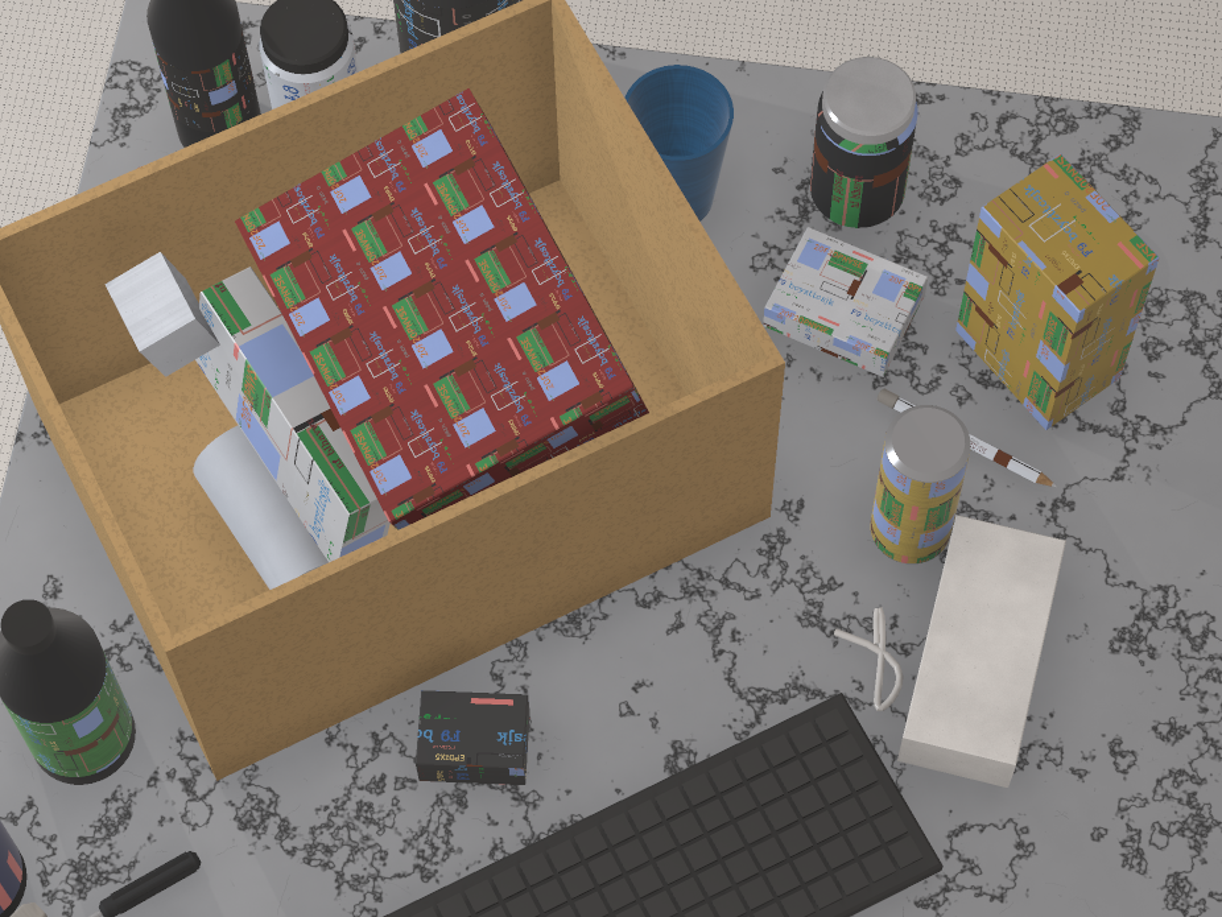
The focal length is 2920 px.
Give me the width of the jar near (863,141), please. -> Around 0.07 metres across.
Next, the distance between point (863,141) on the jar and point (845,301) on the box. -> Somewhere around 0.11 metres.
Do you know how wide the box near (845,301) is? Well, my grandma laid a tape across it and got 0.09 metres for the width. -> 0.09 metres wide.
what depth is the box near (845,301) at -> The camera is 1.94 metres from the box near (845,301).
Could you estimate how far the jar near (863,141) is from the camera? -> 1.89 metres.
